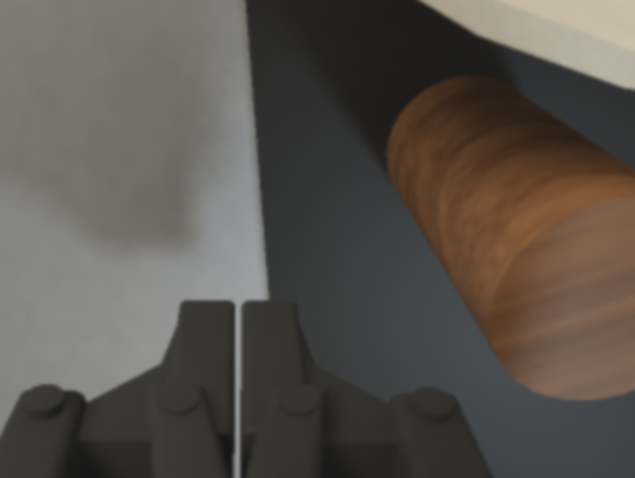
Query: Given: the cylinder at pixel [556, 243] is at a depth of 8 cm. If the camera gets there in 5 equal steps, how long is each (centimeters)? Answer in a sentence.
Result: That comes to 1.6 centimeters.
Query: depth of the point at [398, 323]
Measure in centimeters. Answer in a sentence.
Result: The range from the camera to the point at [398, 323] is 14.9 centimeters.
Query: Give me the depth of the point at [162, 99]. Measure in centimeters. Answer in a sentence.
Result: The z-distance from the camera to the point at [162, 99] is 12.1 centimeters.
